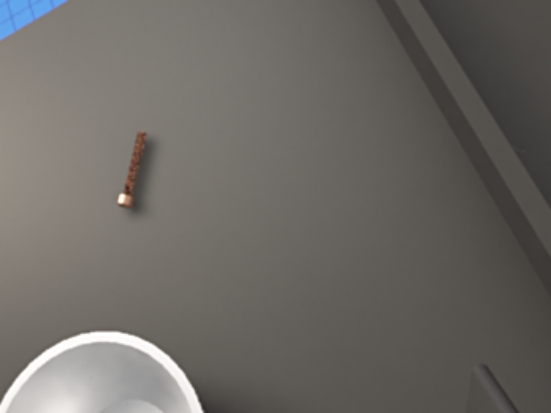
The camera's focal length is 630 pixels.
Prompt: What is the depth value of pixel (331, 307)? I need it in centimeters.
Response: 22.1 cm

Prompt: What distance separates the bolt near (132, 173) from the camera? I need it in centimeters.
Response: 25.8 cm

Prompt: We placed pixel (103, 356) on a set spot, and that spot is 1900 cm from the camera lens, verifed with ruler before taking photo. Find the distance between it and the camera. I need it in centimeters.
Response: I think there's been a mix-up: it looks like 21.6 cm, not 1900 cm.

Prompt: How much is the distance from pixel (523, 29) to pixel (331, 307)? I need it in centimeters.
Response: 12.3 cm

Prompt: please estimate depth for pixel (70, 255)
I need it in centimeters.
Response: 25.7 cm

